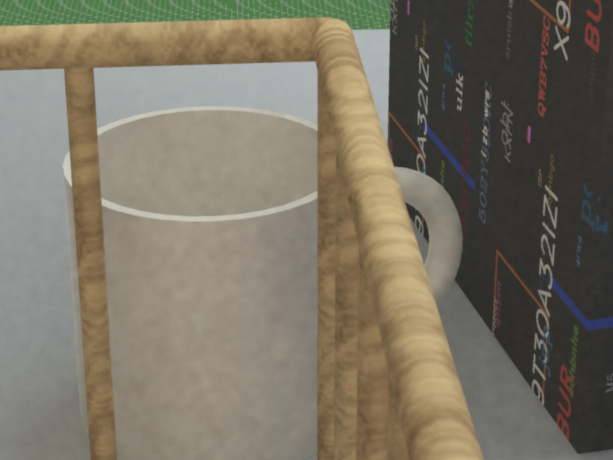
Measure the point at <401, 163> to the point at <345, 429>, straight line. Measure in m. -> 0.263 m
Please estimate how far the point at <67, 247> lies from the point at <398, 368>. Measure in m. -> 0.371 m
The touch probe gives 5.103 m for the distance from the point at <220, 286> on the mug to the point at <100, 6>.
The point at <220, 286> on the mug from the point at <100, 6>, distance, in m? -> 5.103 m
